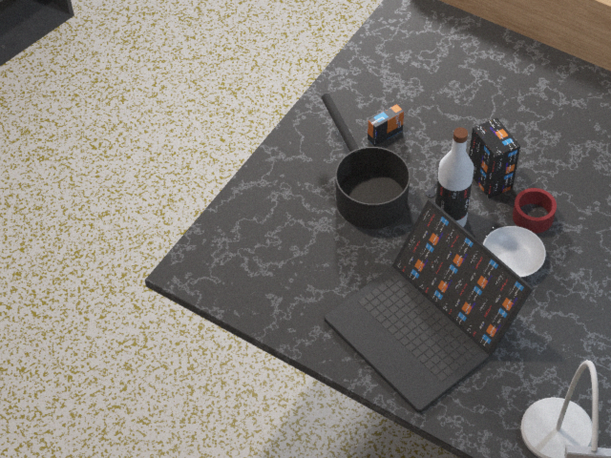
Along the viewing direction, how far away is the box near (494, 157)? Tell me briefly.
Roughly 9.3 ft from the viewpoint.
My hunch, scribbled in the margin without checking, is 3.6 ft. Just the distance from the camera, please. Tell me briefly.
Somewhere near 9.3 ft.
